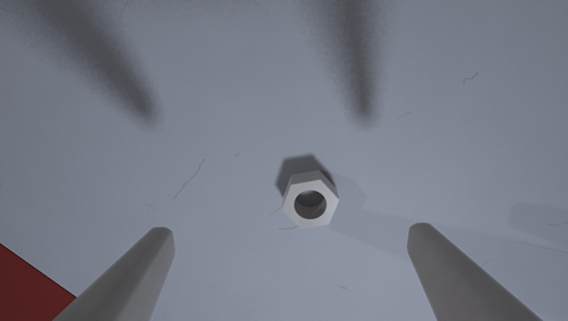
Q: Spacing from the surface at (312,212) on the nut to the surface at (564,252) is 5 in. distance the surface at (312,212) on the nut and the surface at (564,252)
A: 5 in
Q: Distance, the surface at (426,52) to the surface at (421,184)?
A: 2 in
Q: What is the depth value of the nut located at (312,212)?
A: 7 in
